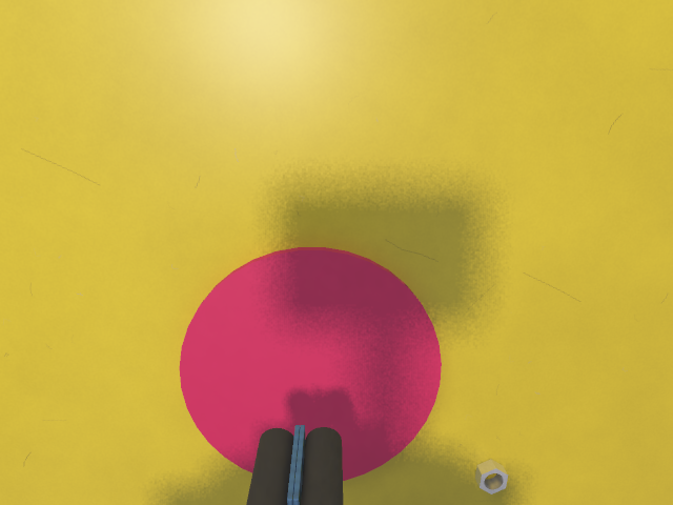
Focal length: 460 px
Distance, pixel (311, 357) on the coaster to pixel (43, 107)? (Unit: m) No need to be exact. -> 0.11
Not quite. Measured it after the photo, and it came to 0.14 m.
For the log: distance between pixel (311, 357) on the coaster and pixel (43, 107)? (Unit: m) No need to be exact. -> 0.14
